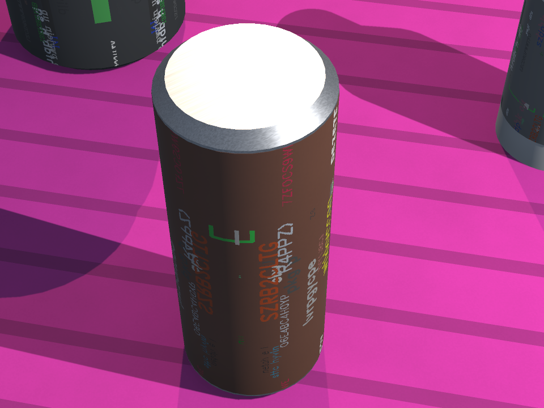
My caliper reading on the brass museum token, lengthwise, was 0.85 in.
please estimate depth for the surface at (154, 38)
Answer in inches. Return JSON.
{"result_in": 18.4}
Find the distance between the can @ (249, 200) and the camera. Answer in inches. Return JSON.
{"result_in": 10.6}
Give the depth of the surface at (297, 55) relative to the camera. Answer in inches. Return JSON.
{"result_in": 10.8}
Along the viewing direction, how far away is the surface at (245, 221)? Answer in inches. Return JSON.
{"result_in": 10.8}
